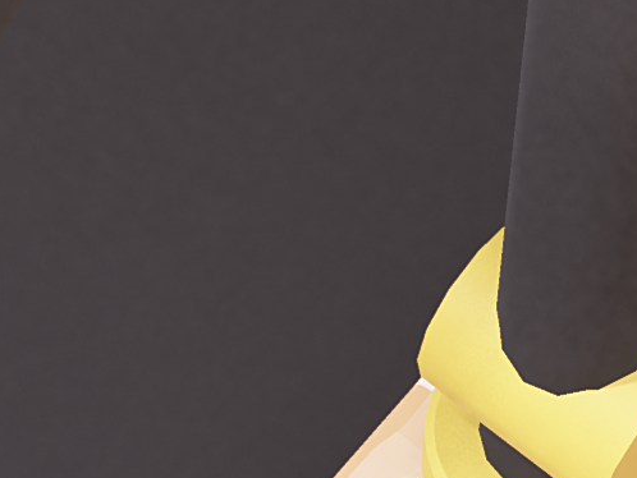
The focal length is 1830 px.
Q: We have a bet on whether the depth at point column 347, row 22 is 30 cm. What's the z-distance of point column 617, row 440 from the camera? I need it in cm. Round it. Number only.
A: 72
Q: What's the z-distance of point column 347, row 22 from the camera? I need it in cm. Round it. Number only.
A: 205
